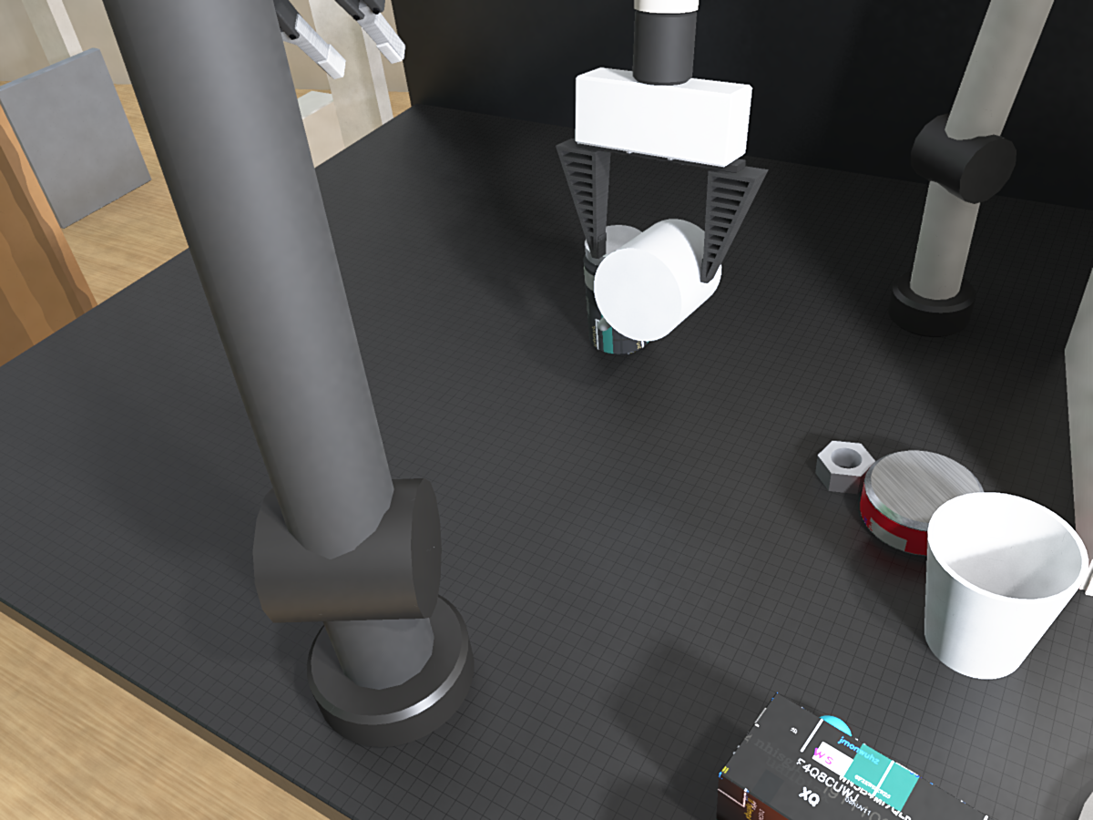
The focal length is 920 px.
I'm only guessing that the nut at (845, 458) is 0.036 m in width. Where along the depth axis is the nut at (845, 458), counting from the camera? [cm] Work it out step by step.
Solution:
Physical size: about 3.9 cm
Edge pixels: (816, 463), (867, 470)
Apparent size = sqrt((867 - 816)^2 + (470 - 463)^2) = 51 px
Depth = focal length * physical size / apparent size = 920 * 3.9 / 51 = 70.4 cm
